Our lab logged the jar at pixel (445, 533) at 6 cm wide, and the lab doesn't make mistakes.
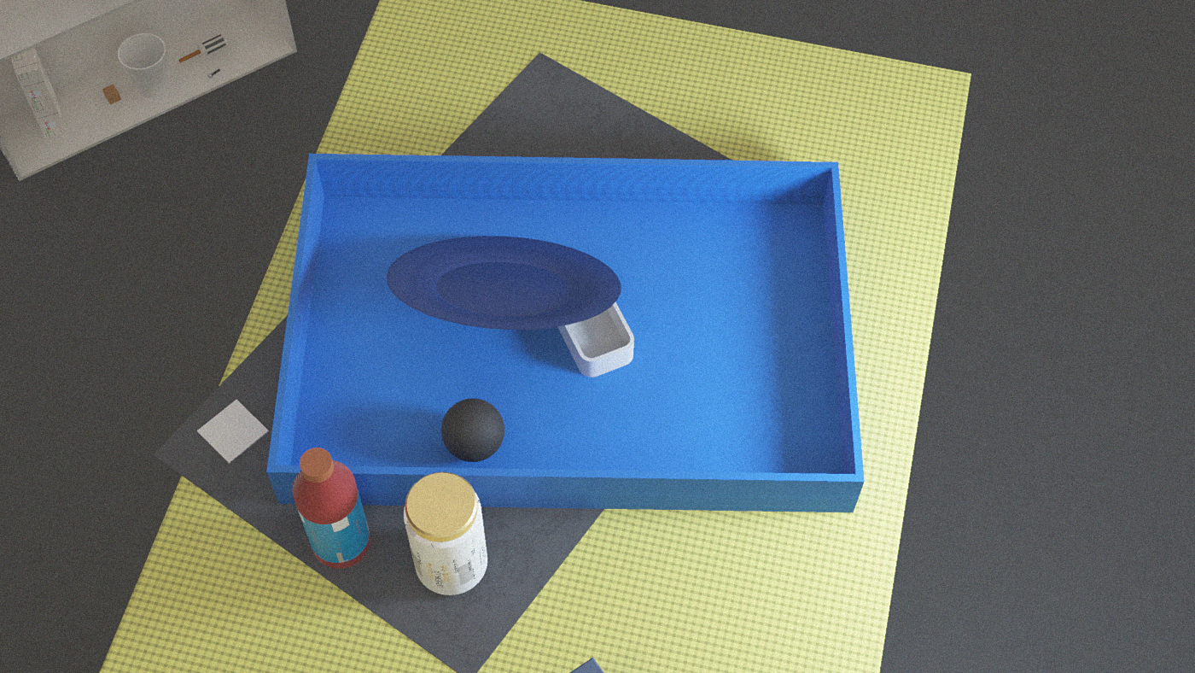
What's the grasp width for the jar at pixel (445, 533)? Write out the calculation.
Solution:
True span = 6.0 cm (given)
So the width is 6.0 cm.
